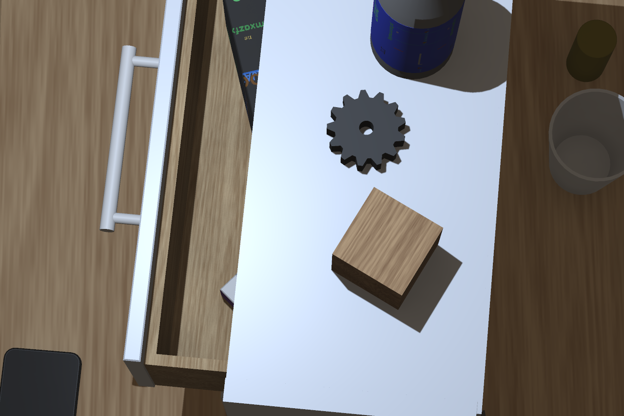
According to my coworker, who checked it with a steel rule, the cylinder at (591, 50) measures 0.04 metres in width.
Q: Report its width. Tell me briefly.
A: Using the given value, 0.04 metres.
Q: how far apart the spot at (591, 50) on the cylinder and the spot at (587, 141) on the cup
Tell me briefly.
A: Straight line: 0.11 metres.
